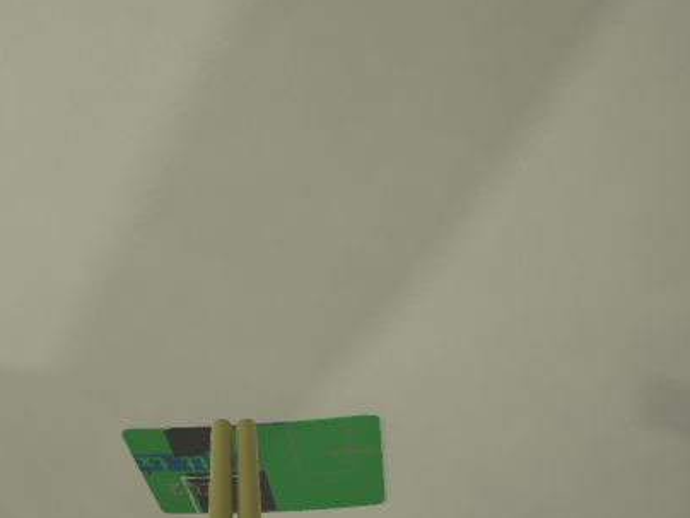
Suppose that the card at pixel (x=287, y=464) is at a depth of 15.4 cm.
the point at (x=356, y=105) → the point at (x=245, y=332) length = 5.4 cm.
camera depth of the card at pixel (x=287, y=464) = 15.4 cm.
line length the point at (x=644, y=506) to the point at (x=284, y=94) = 18 cm.
